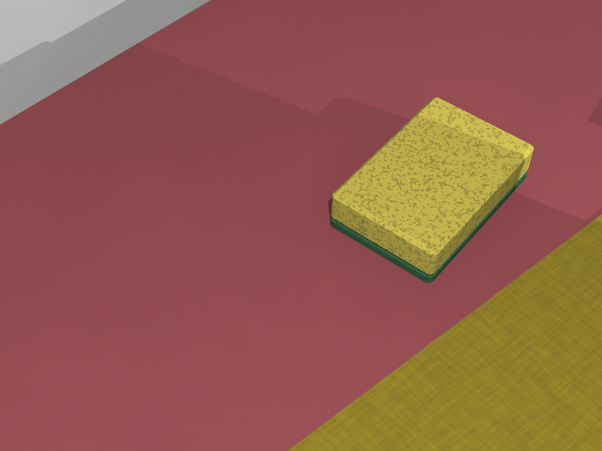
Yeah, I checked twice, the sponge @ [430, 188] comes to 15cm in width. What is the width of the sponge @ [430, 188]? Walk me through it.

Physical size = 15.0 cm (from the question)
So the width is 15.0 cm.
